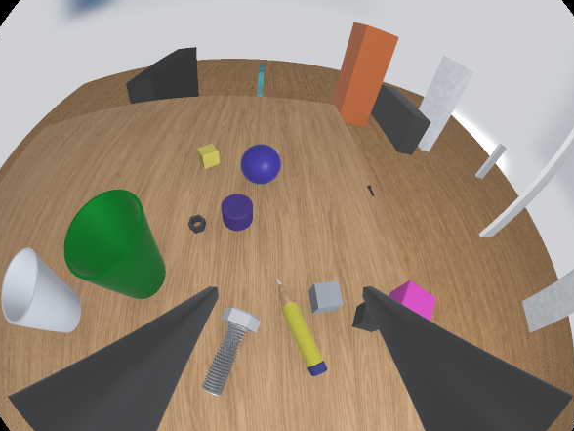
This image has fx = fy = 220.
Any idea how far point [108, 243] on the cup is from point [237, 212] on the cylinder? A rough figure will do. It comes to 0.16 m.
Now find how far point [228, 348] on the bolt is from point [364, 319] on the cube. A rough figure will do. Estimated: 0.13 m.
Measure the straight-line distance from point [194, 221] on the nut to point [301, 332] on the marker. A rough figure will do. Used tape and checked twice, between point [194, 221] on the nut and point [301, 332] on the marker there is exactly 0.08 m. I get 0.08 m.
